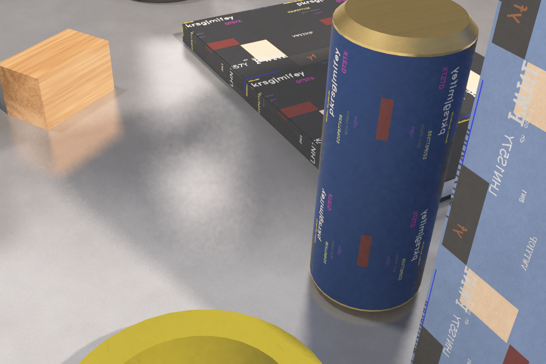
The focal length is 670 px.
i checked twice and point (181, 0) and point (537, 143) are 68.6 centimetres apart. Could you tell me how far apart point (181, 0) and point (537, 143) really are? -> 68.6 centimetres
